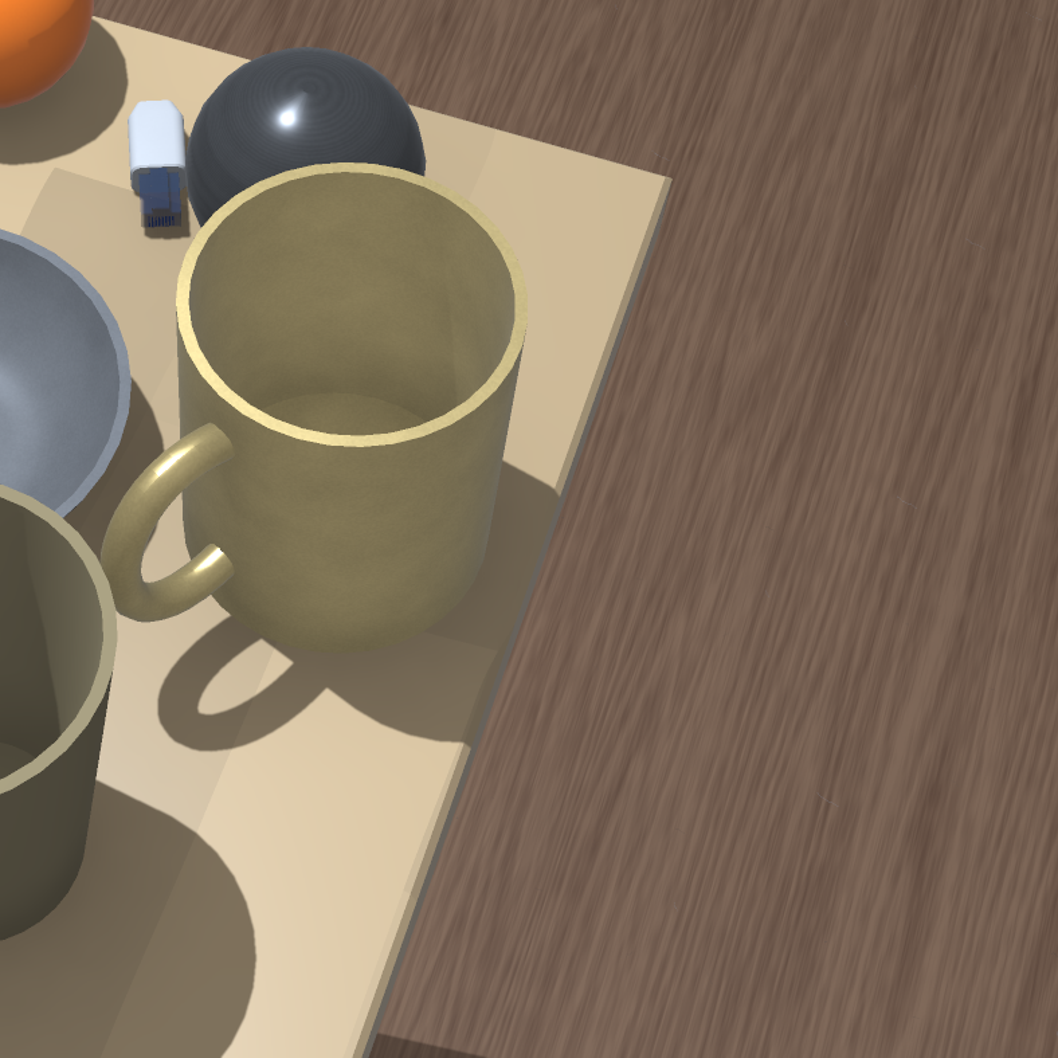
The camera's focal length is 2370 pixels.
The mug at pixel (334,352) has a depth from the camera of 63.9cm.
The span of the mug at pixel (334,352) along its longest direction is 12.5cm.
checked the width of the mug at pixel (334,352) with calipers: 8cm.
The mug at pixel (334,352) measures 8cm across.
